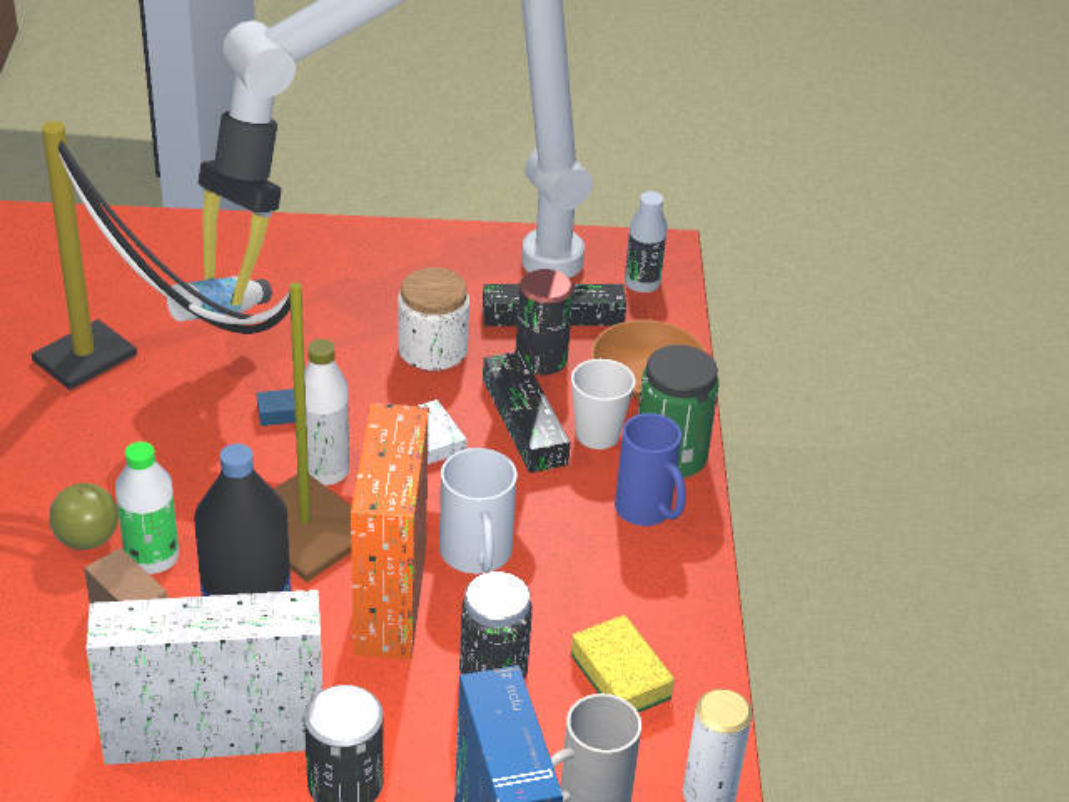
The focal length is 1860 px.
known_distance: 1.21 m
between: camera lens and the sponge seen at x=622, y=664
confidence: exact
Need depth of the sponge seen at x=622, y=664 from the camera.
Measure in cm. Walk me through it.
Distance from the camera = 121.0 cm (your figure)
No estimate is needed, so the answer is 121.0 cm.
